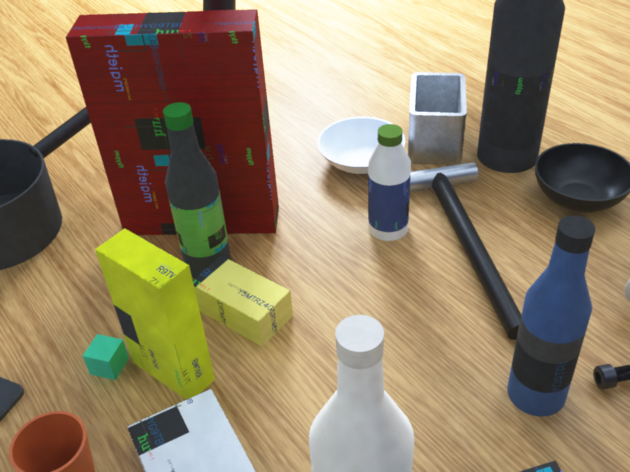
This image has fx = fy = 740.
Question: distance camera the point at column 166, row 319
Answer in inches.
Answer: 27.7in

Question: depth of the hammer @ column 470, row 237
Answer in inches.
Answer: 36.4in

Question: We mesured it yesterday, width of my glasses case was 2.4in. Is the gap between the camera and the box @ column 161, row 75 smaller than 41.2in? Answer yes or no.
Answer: Yes

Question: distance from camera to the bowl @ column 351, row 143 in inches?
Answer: 44.3in

